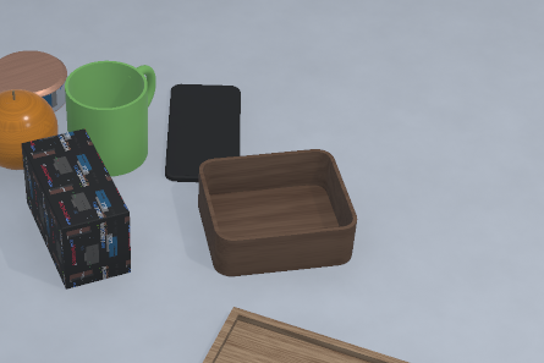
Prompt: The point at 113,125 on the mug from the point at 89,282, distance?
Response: My estimate is 6.6 inches.

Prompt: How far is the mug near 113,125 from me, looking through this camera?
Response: Its depth is about 48.1 inches.

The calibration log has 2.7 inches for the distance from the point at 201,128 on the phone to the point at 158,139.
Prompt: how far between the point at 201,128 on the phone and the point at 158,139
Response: Straight line: 2.7 inches.

